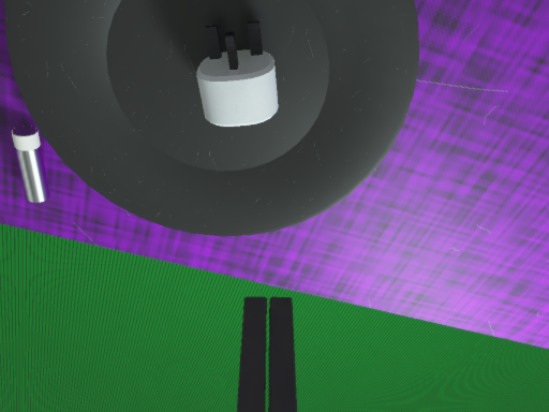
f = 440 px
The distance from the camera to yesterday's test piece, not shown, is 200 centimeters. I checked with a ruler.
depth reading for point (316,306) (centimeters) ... 154
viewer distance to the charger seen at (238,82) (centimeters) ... 21
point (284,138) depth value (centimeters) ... 28
